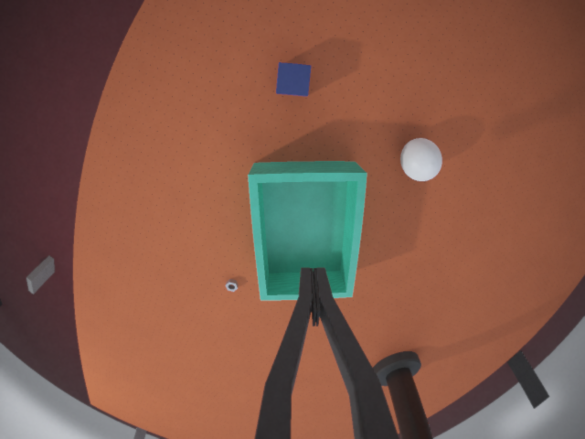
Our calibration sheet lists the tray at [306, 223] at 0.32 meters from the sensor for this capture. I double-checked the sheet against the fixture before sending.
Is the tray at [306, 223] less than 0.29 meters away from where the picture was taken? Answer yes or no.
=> No
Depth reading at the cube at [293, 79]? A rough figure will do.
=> Roughly 0.22 meters
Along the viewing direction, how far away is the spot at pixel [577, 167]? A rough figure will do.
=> Roughly 0.29 meters
